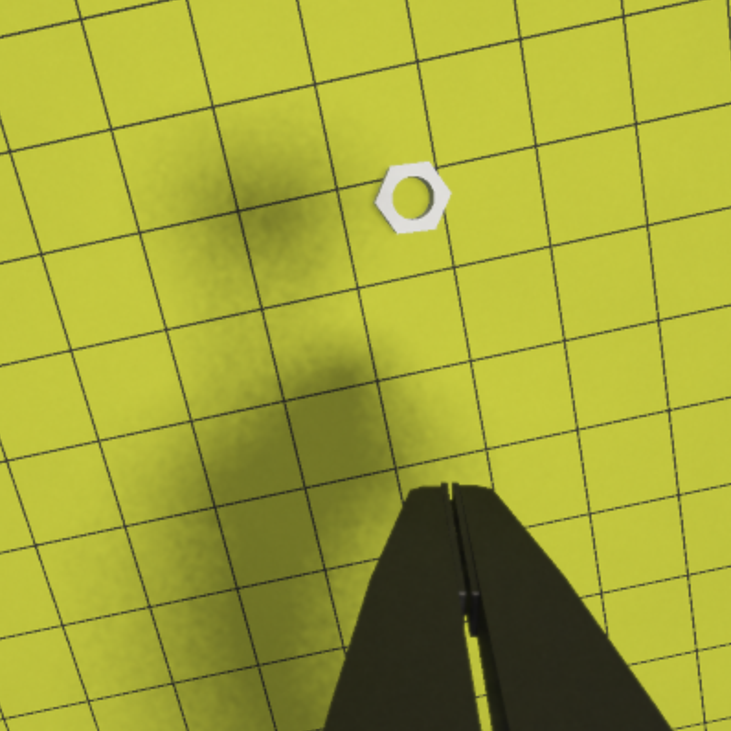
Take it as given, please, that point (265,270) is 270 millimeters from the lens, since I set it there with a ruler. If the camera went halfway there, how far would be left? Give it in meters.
0.135
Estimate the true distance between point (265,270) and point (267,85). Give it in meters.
0.069
